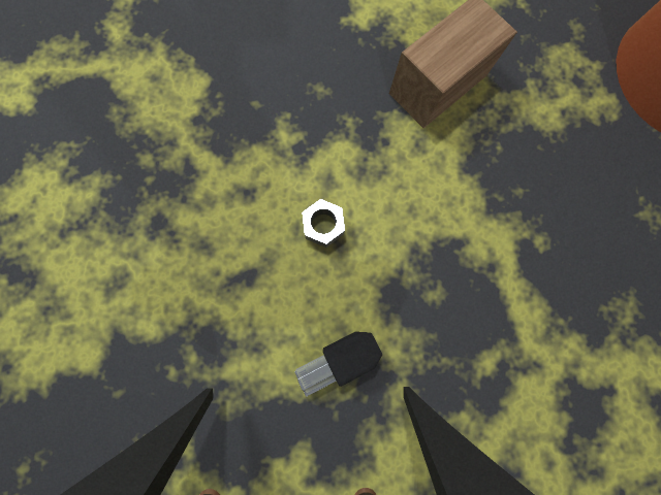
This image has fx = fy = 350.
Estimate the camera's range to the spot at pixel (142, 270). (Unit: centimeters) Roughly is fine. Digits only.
17

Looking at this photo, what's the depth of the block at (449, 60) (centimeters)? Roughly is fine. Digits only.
16

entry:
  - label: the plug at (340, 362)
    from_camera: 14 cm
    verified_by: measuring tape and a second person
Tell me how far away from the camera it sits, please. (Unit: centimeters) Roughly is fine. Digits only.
14

